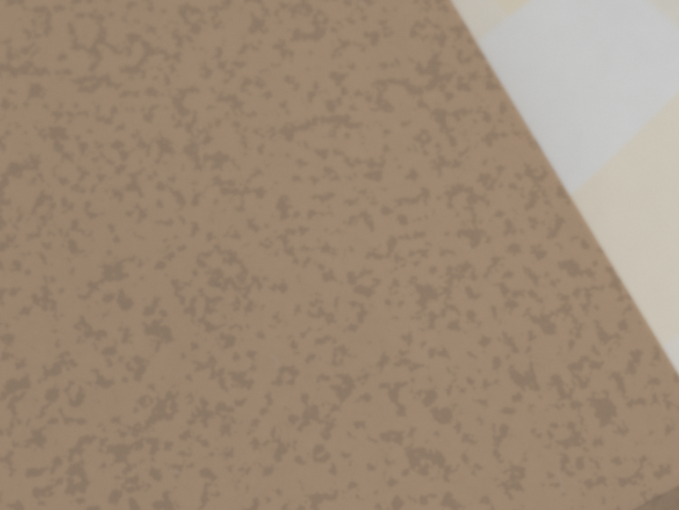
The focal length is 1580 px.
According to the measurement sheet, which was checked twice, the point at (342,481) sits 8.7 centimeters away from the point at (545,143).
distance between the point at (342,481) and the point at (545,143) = 8.7 centimeters.
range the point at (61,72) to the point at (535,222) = 5.2 centimeters.
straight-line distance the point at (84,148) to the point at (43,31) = 1.5 centimeters.
